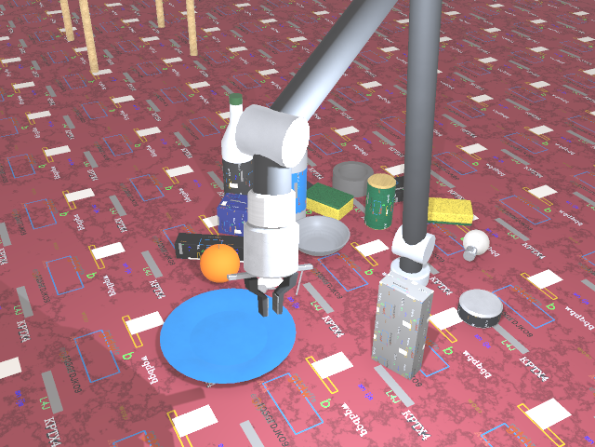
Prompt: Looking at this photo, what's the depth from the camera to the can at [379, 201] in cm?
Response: 152

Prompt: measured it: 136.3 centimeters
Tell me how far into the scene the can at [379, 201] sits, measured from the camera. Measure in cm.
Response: 136.3

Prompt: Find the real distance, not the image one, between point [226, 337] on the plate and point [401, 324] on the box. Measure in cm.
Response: 30.7

